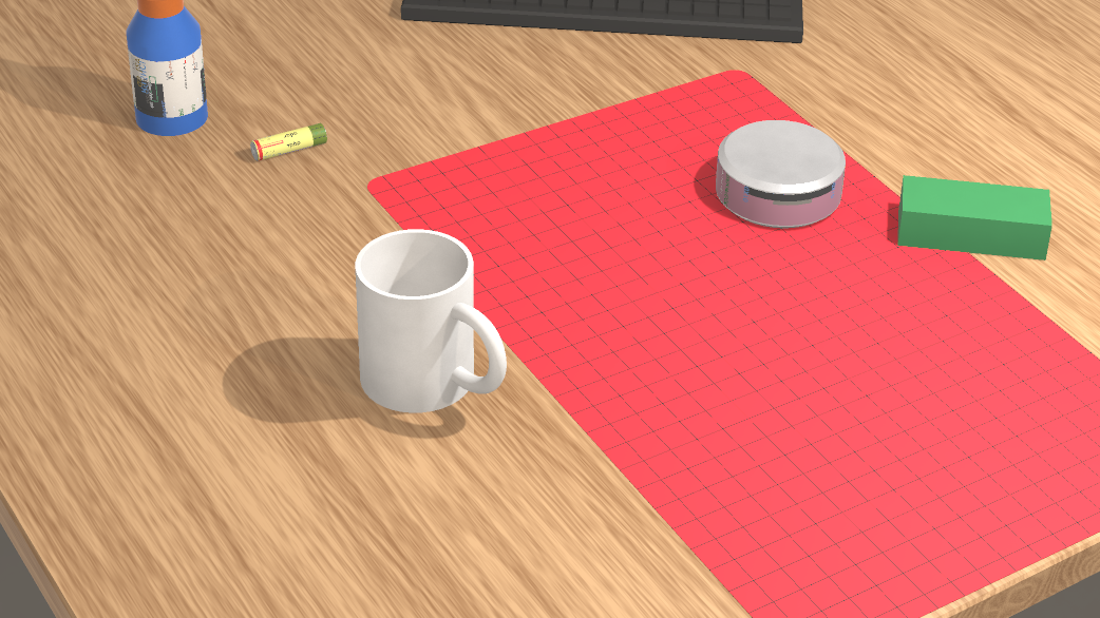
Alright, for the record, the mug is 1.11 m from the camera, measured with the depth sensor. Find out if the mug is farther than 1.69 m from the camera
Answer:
Nope.
